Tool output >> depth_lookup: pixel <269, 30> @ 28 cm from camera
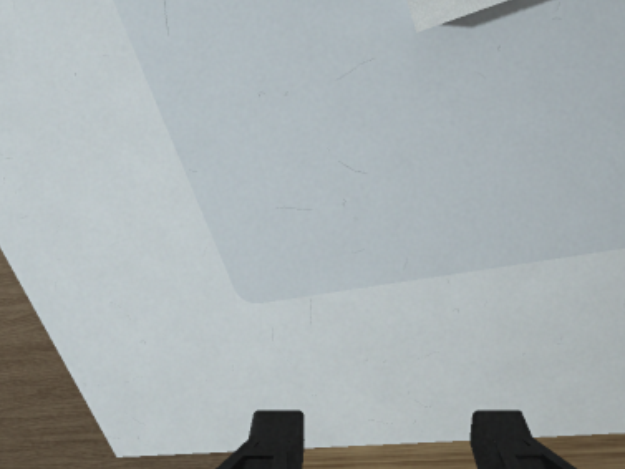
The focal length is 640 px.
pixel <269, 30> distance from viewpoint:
28 cm
